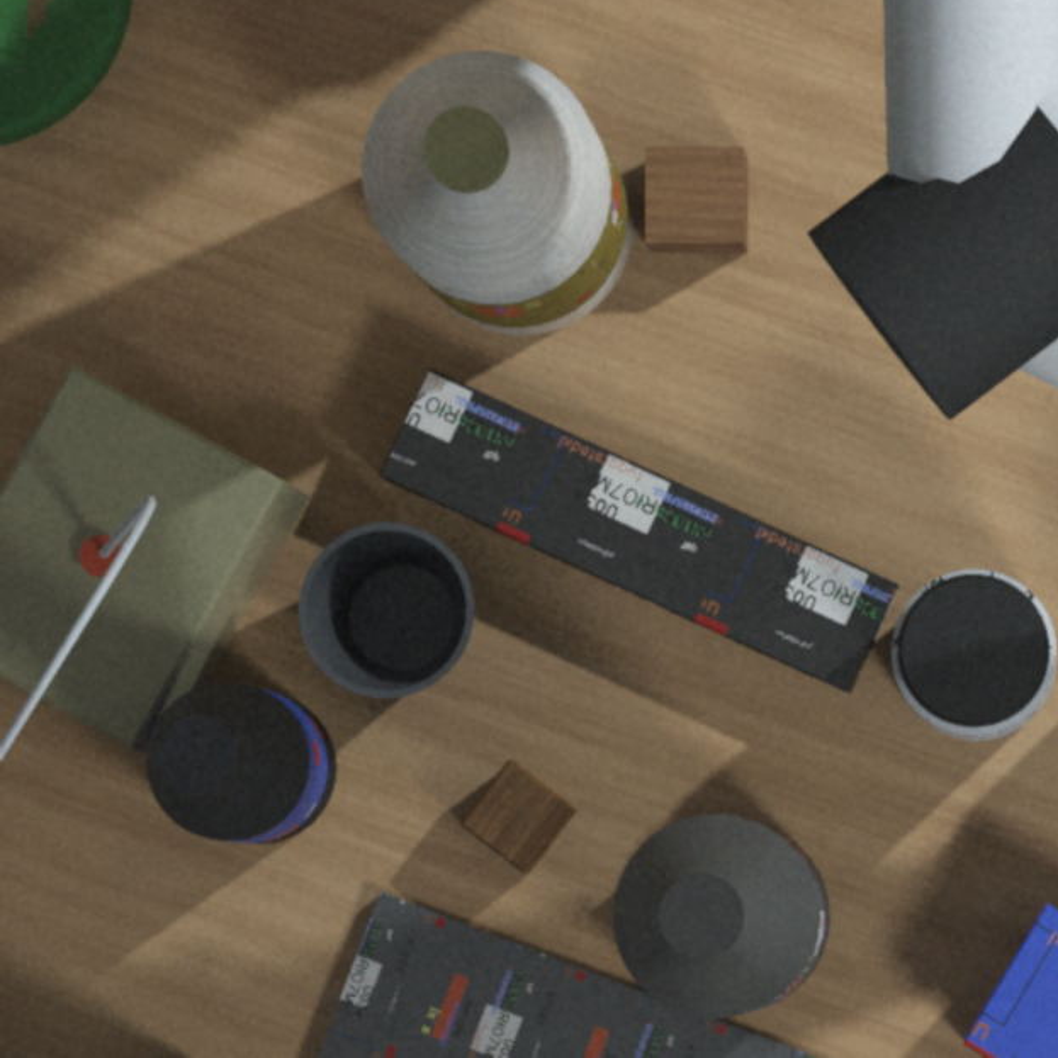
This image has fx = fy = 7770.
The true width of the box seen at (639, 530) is 5 centimeters.
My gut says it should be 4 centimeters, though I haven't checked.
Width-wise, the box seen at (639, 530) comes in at 5 centimeters.
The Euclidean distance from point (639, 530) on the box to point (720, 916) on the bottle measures 31 centimeters.
